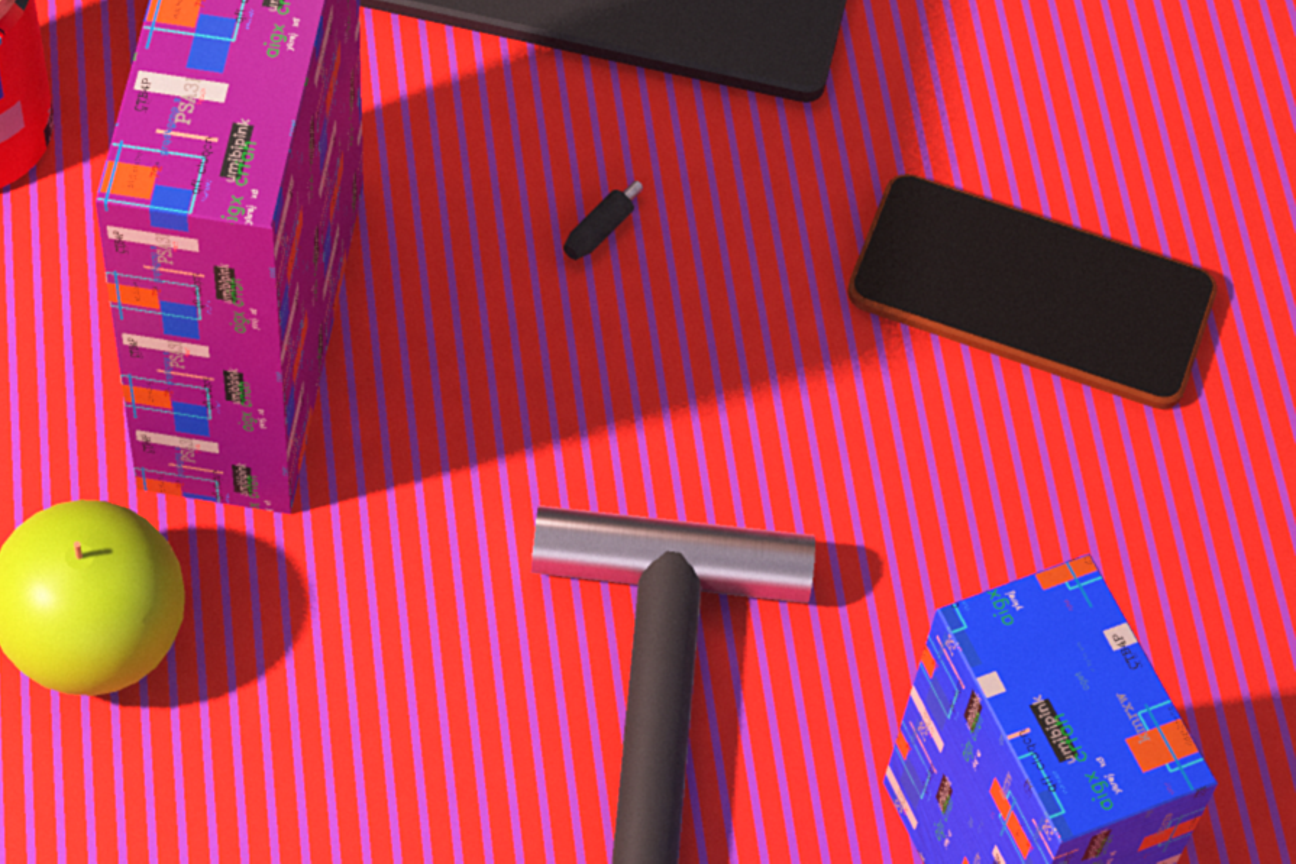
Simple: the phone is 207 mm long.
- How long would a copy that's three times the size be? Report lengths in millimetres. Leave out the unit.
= 621
